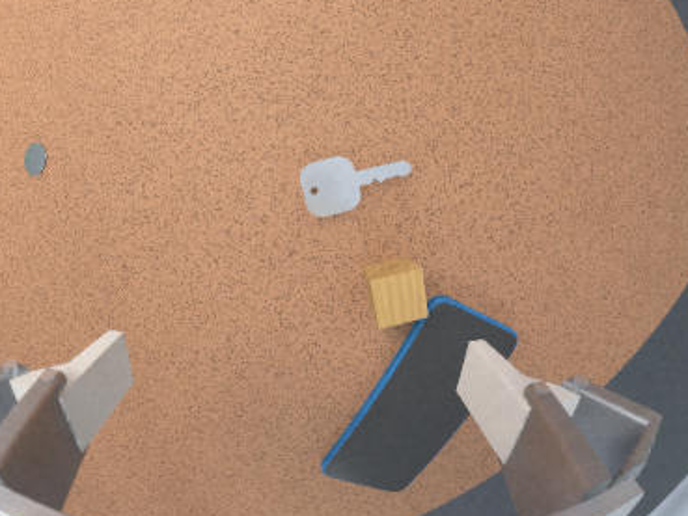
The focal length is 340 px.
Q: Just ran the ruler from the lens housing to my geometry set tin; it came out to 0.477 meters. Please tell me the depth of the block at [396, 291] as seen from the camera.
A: 0.158 meters
